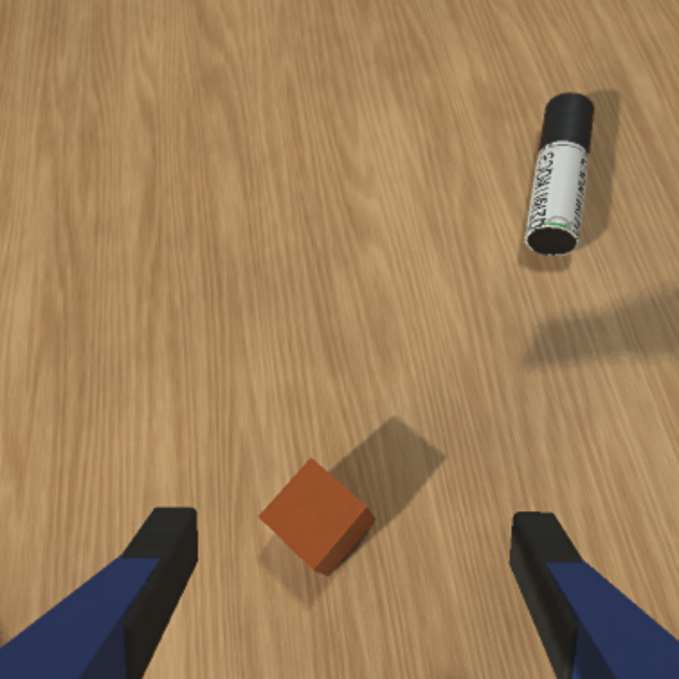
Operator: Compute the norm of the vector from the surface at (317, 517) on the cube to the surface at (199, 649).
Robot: around 6.3 centimetres
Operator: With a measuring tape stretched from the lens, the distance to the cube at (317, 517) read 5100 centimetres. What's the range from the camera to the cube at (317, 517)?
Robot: 5100 centimetres can't be right. It looks like about 19.5 centimetres.
